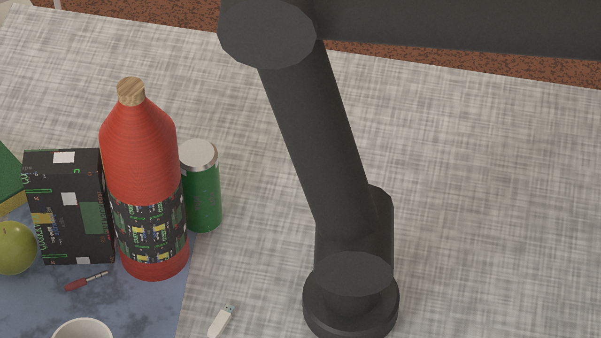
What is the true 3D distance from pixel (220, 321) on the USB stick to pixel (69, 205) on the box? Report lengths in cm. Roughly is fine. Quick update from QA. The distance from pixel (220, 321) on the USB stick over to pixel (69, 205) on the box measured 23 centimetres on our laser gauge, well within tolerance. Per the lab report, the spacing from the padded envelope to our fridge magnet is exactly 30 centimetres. You said it's 23 centimetres.
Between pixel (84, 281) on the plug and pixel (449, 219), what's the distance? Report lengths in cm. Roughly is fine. It comes to 48 centimetres.
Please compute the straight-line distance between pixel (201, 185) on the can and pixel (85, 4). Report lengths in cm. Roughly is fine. 133 centimetres
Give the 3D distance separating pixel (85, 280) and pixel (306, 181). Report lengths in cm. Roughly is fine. 39 centimetres
